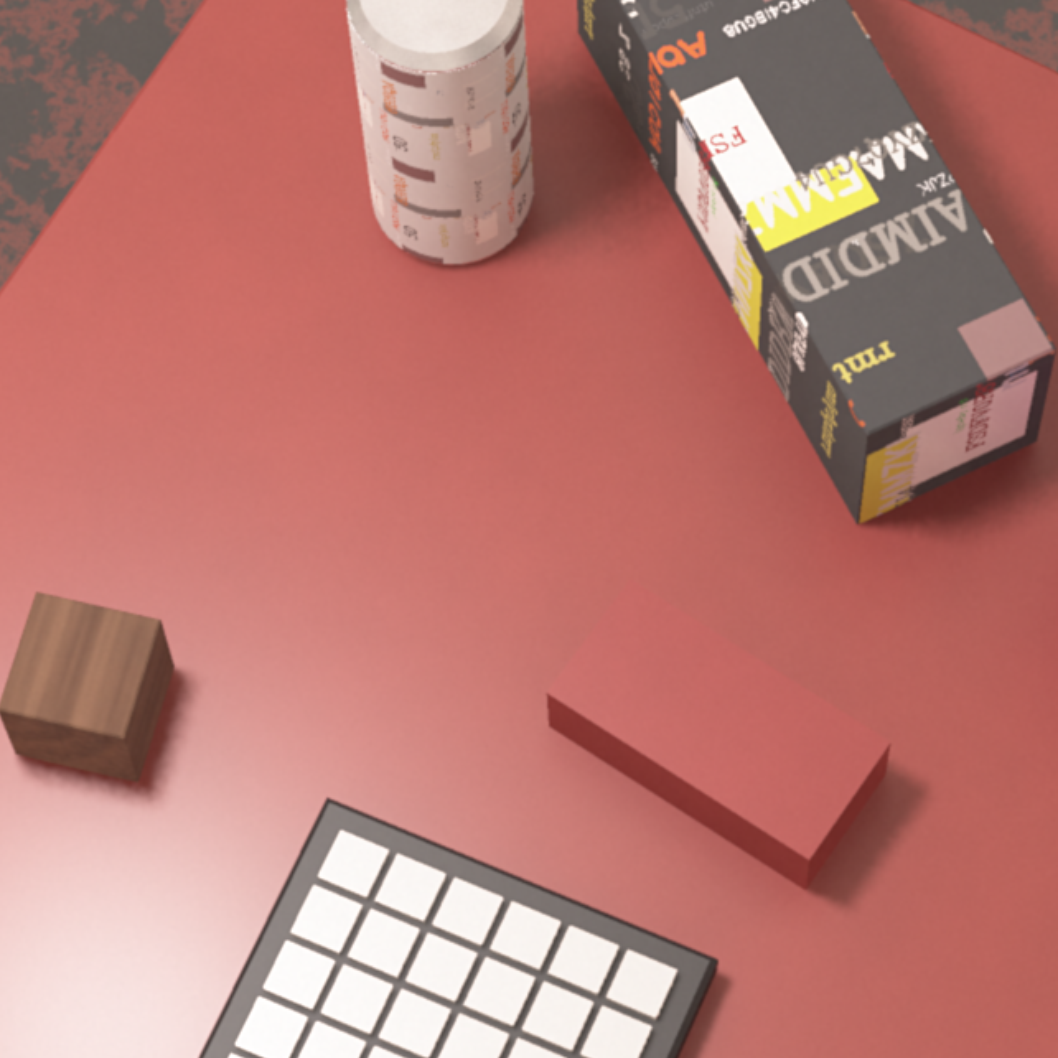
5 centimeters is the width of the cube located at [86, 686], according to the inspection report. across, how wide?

5 centimeters.

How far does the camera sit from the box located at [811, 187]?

135 centimeters.

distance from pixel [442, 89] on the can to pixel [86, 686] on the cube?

23 centimeters.

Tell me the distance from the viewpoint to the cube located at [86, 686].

130 centimeters.

